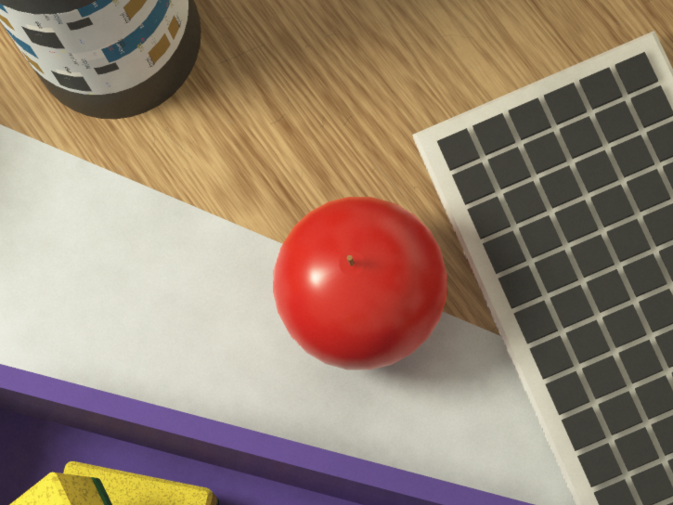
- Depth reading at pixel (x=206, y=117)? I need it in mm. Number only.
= 1325
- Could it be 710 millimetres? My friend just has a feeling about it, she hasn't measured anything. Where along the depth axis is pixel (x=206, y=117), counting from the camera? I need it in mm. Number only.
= 1325
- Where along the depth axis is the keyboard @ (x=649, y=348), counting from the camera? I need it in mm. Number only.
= 1252
